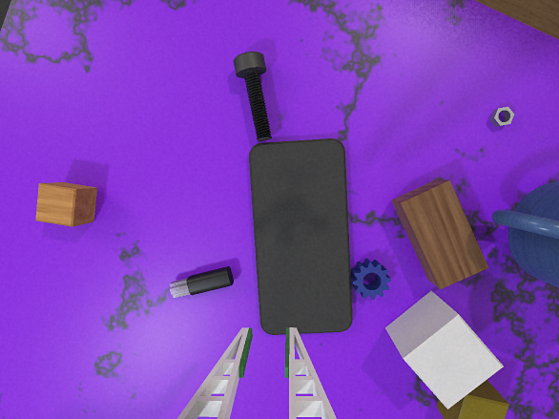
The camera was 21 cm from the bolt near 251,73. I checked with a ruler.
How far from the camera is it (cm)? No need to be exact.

21 cm from the camera.

